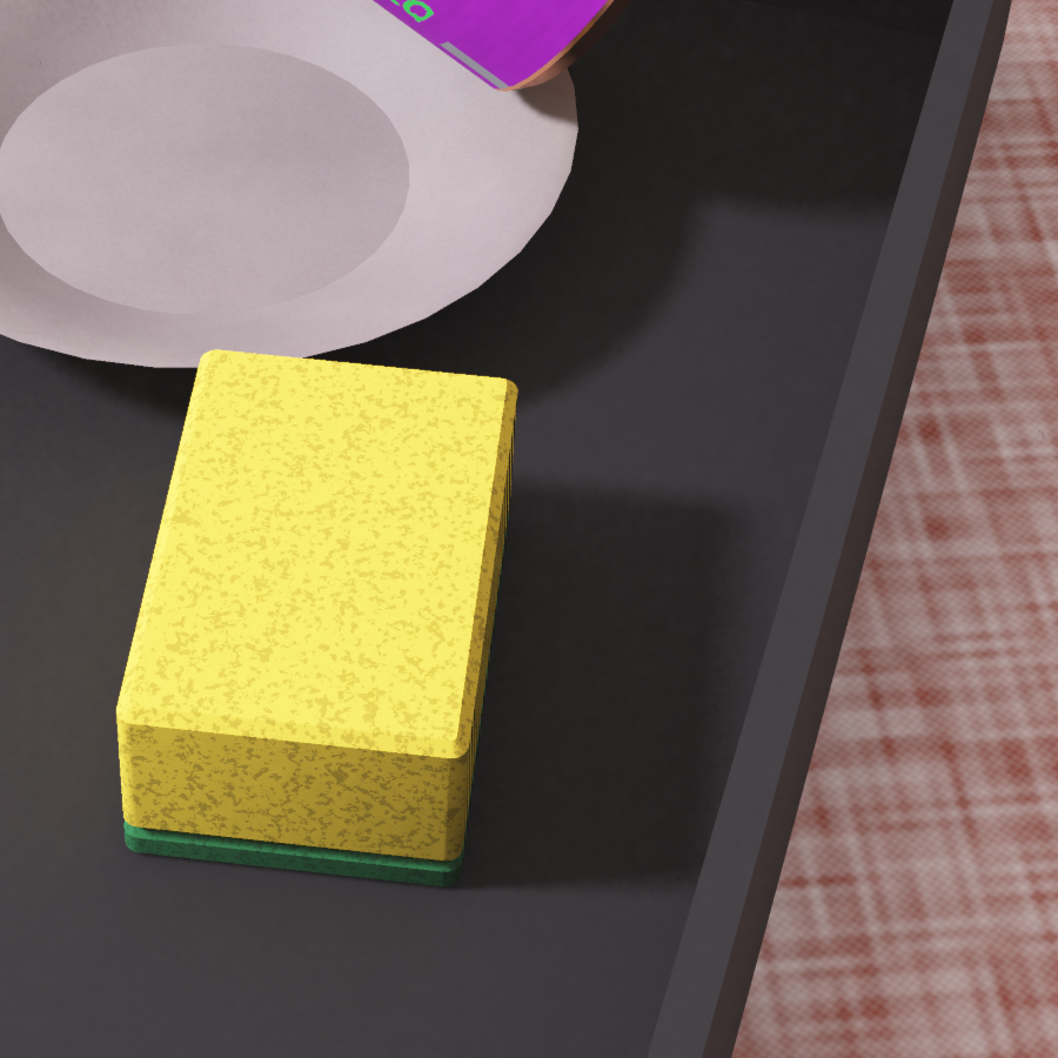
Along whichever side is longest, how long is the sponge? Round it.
0.09 m

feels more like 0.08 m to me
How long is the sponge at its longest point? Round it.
0.09 m

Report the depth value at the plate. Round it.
0.64 m

